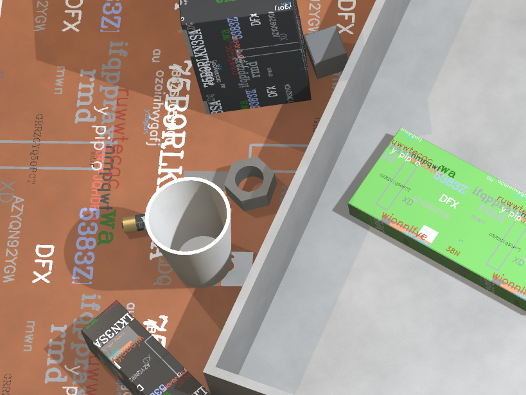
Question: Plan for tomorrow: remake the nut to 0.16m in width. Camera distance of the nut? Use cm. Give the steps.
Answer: True size ≈ 4.4 cm
Edge pixels: (225, 190), (275, 177)
Size in pixels = √((275 − 225)² + (190 − 177)²) = 52 px
Focal length ≈ 2580 px
Depth = focal length × true size / size in pixels = 2580 × 4.4 / 52 = 218.3 cm
